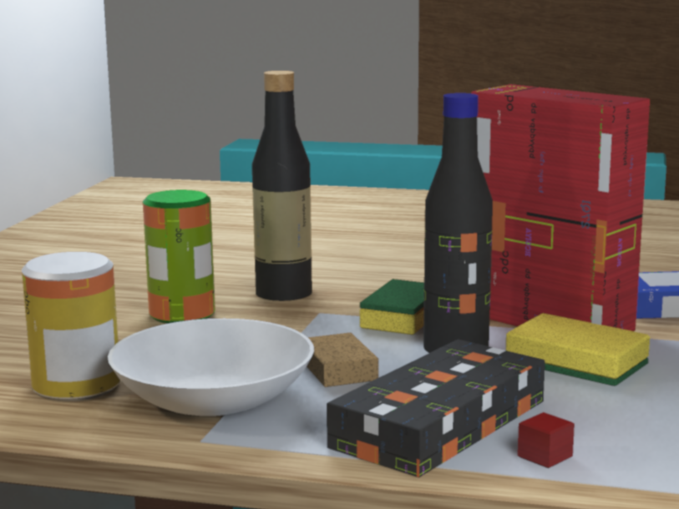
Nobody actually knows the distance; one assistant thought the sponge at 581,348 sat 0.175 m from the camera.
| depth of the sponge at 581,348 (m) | 1.051 |
